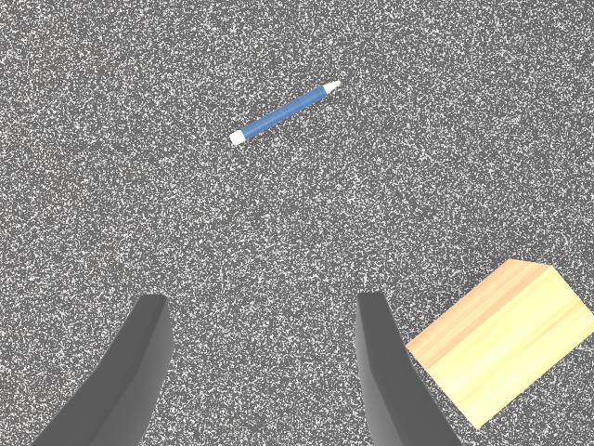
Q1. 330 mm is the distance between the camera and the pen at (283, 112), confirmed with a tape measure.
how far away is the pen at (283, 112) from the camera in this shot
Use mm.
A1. The depth is 330 millimeters.

